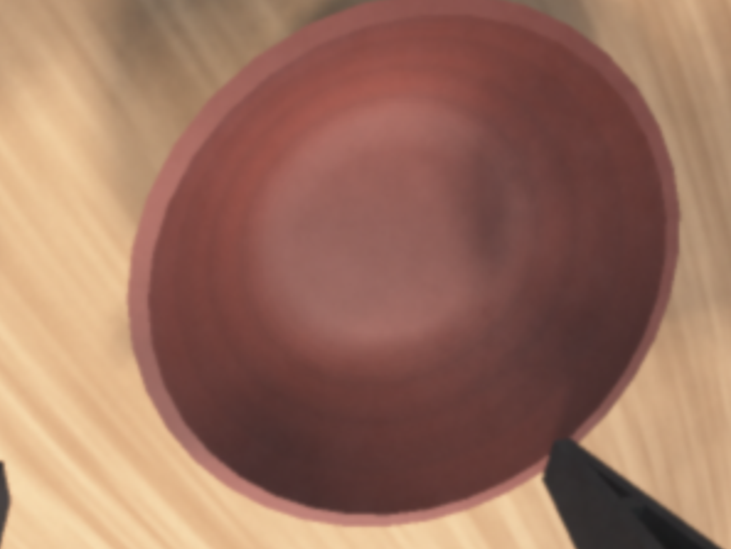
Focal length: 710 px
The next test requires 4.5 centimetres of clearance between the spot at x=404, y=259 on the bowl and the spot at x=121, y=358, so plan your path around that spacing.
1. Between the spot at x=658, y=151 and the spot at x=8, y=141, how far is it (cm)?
10.9
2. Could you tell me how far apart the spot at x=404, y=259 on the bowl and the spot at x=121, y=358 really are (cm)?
5.7
